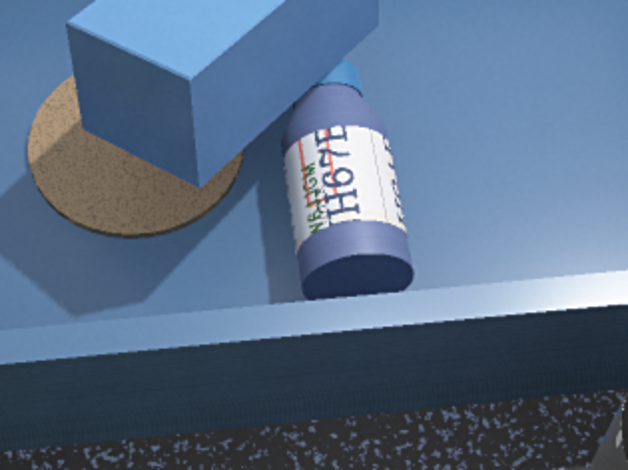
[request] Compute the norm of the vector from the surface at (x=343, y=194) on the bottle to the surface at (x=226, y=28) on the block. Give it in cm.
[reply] As the crow flies, the surface at (x=343, y=194) on the bottle to the surface at (x=226, y=28) on the block is 8.2 centimeters.
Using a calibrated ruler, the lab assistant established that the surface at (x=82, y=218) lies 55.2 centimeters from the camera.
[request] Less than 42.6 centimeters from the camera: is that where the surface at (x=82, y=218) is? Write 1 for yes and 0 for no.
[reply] 0
